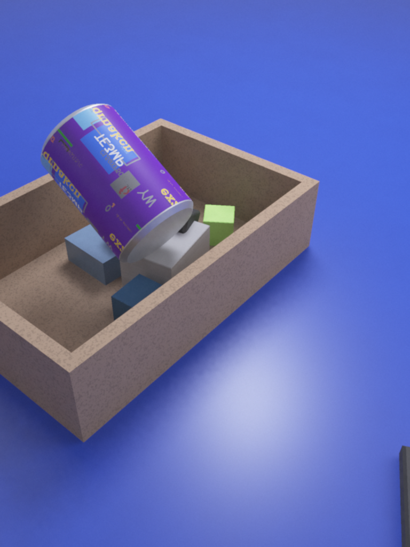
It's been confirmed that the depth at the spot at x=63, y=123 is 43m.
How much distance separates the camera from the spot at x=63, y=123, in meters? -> About 0.444m, going by the photo. Is 43m a typo?
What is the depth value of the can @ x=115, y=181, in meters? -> It's 0.437m away.
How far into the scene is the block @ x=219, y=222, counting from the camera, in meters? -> Close to 0.569m.
